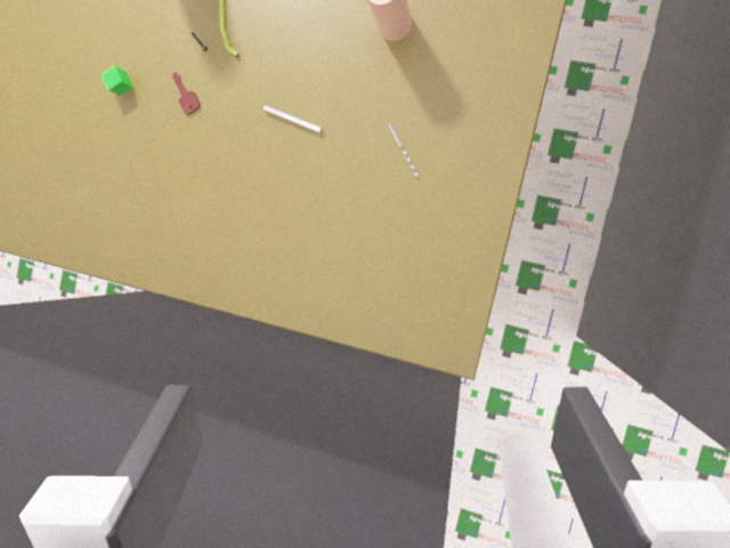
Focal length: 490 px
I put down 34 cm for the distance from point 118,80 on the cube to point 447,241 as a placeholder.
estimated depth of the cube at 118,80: 50 cm
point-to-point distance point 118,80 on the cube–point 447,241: 37 cm
